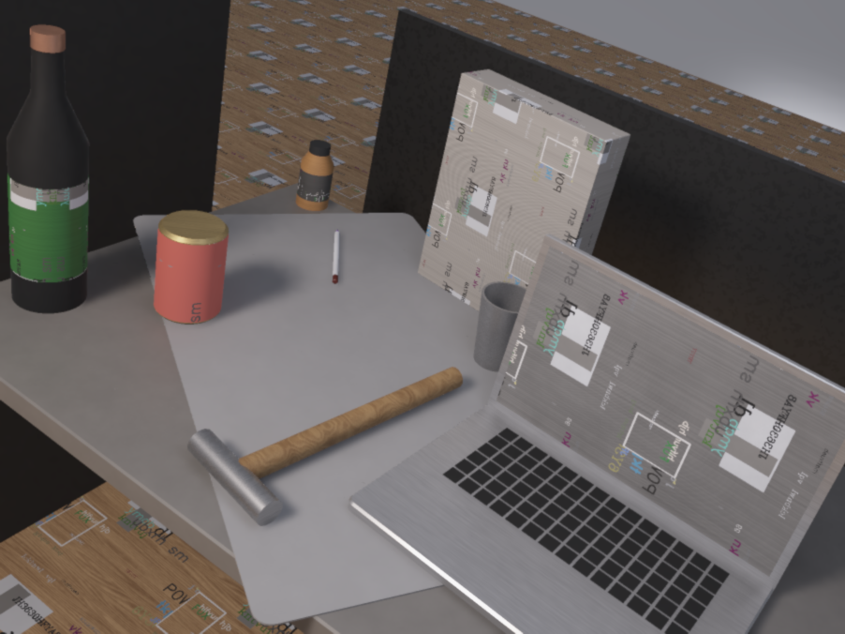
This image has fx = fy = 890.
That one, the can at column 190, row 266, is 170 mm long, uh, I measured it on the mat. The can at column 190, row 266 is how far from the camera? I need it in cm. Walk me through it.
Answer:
Actual size ≈ 17.0 cm (from the question)
Edge pixels: (187, 324), (194, 211)
Size in pixels = √((194 - 187)² + (324 - 211)²) = 113 px
Distance = focal length · actual size / size in pixels = 890 · 17.0 / 113 = 133.9 cm
